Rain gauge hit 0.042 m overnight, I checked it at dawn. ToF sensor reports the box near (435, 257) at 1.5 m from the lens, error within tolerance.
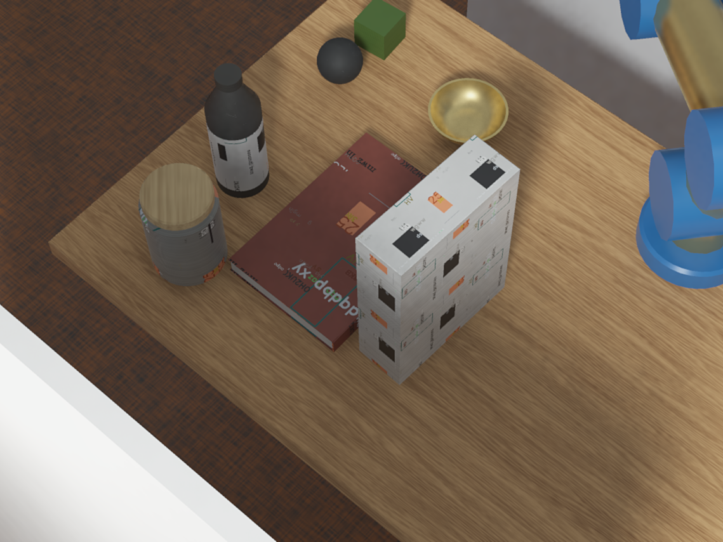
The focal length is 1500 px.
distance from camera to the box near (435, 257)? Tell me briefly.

The camera is 1.5 m from the box near (435, 257).

